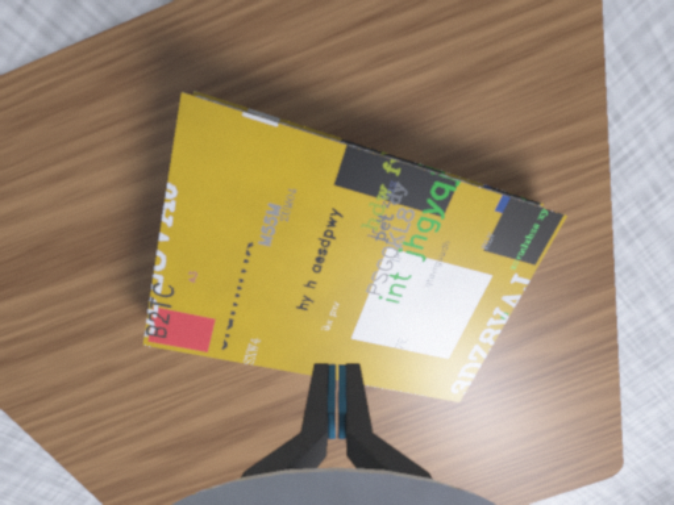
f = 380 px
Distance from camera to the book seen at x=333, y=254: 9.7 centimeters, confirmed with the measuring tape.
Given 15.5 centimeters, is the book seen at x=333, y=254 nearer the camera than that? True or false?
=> True
